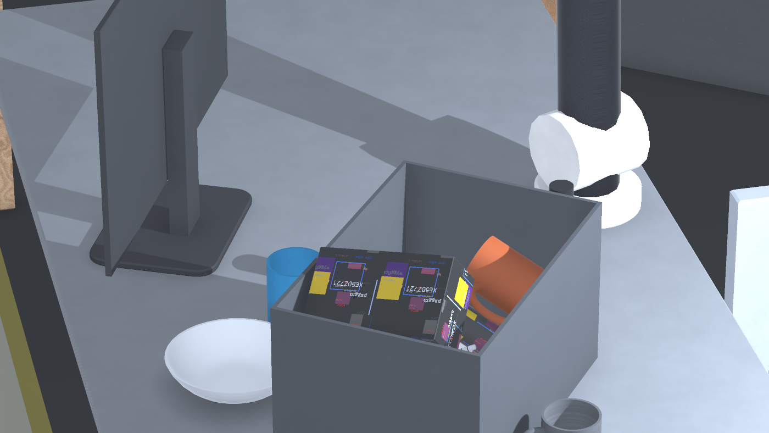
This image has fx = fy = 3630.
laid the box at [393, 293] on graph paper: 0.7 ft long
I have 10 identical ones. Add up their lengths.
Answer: 7 ft
